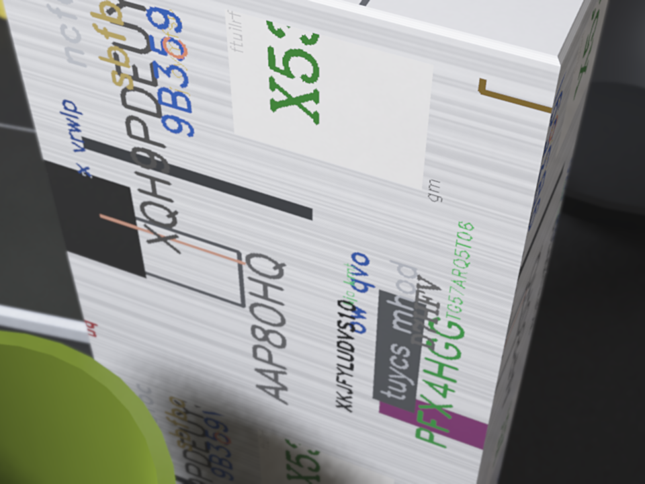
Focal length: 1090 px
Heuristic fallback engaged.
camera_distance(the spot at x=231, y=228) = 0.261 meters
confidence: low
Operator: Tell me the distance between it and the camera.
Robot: The distance from the camera to the spot at x=231, y=228 is 0.191 meters.
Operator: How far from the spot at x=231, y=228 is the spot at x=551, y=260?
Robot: As the crow flies, the spot at x=551, y=260 to the spot at x=231, y=228 is 0.171 meters.
